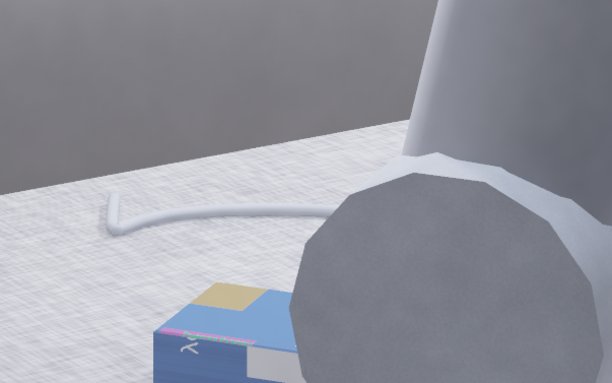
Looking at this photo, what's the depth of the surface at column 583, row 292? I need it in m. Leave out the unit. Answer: 0.946
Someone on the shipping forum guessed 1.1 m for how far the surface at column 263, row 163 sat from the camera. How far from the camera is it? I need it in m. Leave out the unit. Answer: 1.663
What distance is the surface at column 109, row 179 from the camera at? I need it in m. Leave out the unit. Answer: 1.632
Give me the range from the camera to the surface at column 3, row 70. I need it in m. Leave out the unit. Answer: 1.808
